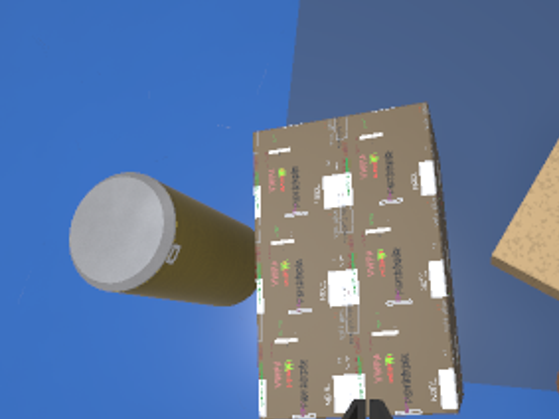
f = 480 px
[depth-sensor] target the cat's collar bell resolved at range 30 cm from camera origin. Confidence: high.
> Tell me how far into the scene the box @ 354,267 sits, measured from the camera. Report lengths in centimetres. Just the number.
25.1
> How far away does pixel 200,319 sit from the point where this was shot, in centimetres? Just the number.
38.1
